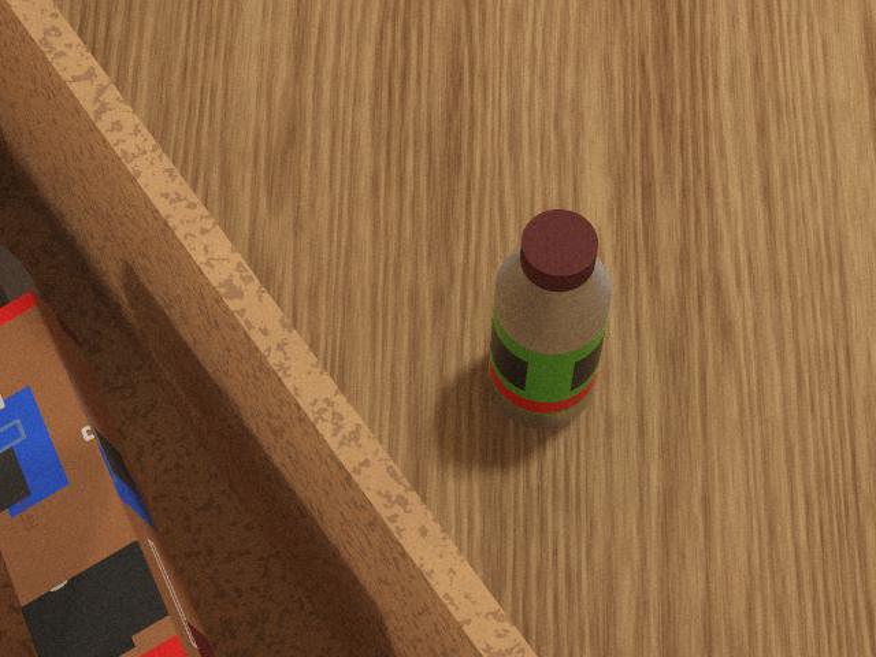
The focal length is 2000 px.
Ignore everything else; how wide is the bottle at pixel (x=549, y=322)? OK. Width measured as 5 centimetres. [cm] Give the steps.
True size = 5.0 cm (your figure)
So the width is 5.0 cm.
